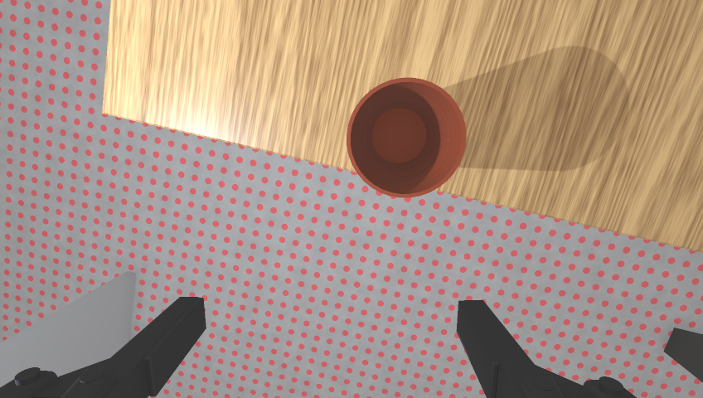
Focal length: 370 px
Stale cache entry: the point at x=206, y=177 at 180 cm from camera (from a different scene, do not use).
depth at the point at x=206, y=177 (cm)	133
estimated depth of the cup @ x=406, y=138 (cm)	38
